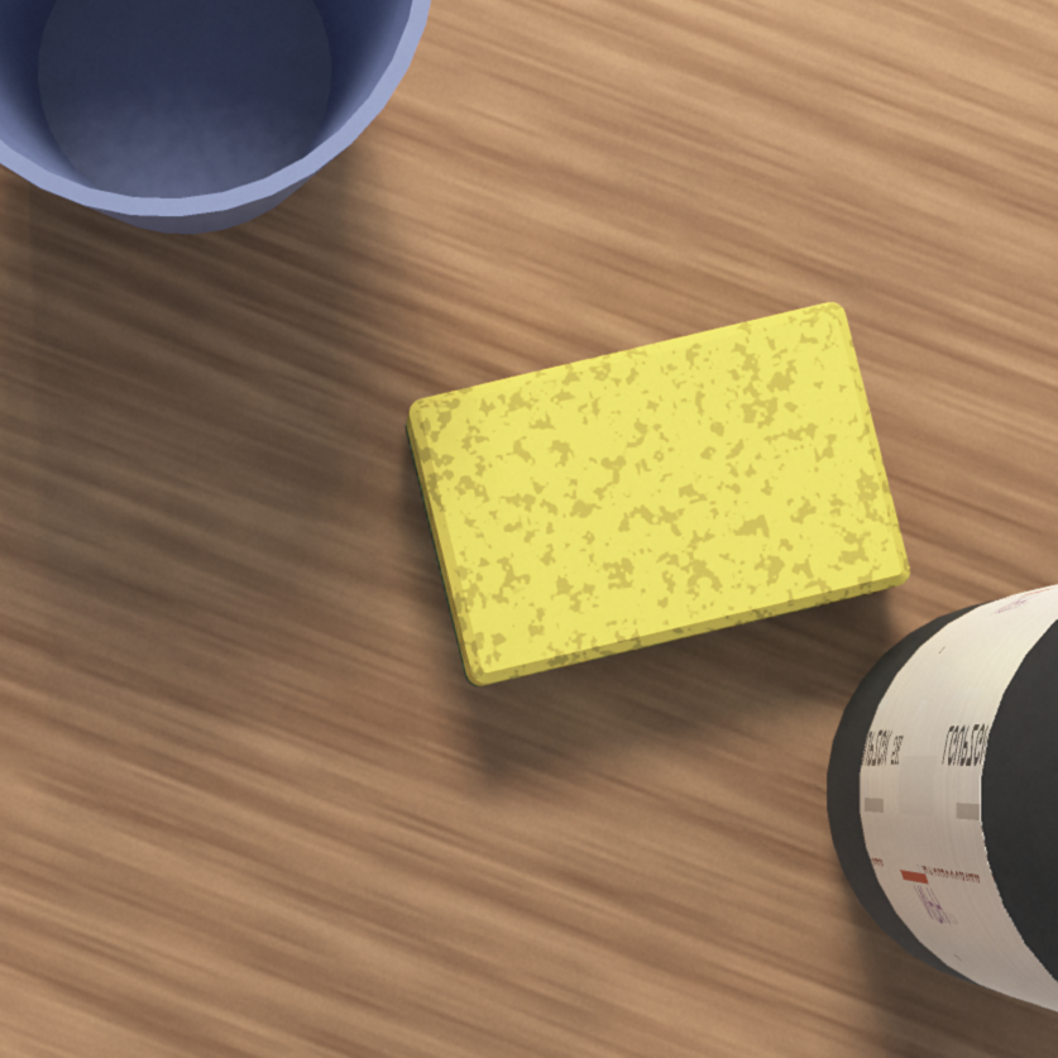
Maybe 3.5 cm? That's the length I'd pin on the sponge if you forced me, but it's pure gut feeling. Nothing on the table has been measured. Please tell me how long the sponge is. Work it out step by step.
Depth ≈ 63.9 cm
Edges: (434, 546), (876, 441)
Size in the image = sqrt((876 - 434)^2 + (546 - 441)^2) = 454 px
Focal length ≈ 3380 px
Real size = depth * size in the image / focal length = 63.9 * 454 / 3380 = 8.6 cm
